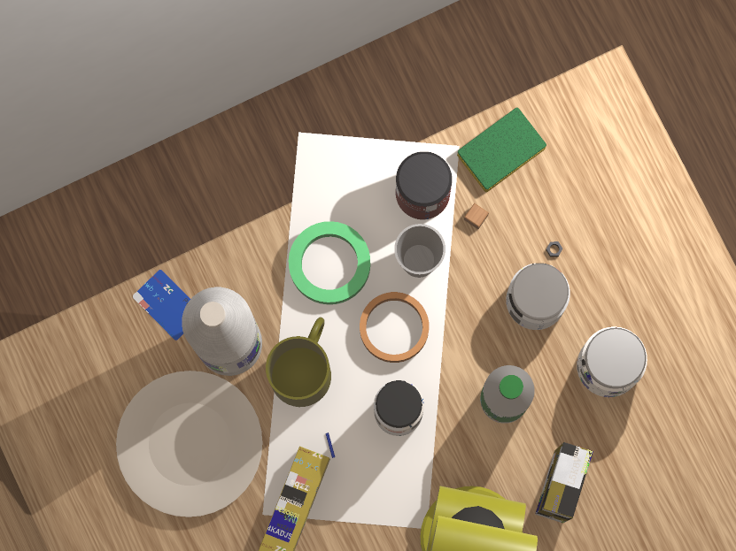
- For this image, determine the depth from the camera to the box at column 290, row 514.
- about 3.03 metres
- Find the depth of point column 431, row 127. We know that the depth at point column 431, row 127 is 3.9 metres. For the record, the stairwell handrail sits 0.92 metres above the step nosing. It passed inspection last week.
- 3.9 metres
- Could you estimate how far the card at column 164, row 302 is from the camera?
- about 3.09 metres
